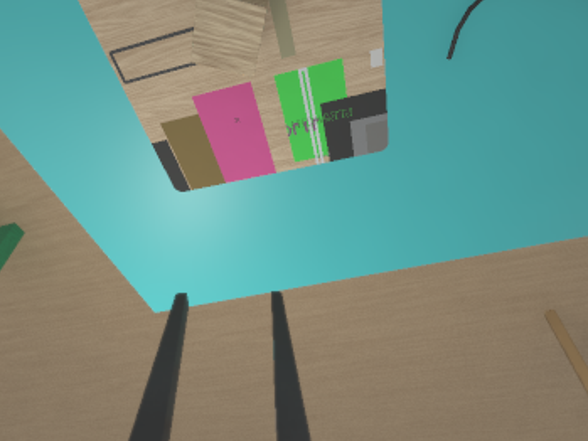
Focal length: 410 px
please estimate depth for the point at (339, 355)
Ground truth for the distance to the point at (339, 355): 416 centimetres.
416 centimetres
